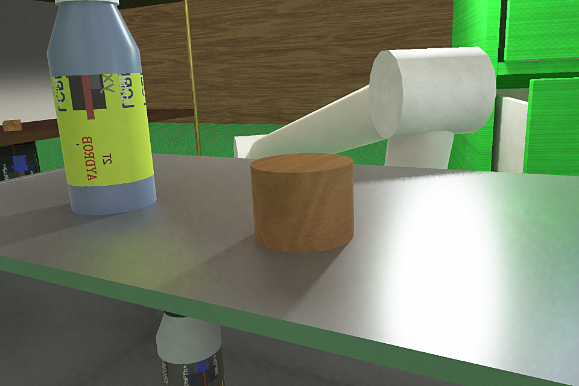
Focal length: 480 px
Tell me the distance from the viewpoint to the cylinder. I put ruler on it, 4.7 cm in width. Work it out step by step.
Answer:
Actual size: about 4.7 cm (from the question)
Edges: (253, 203), (353, 201)
Size in pixels = sqrt((353 - 253)^2 + (203 - 201)^2) = 100 px
Distance from the camera = focal length * actual size / size in pixels = 480 * 4.7 / 100 = 22.6 cm
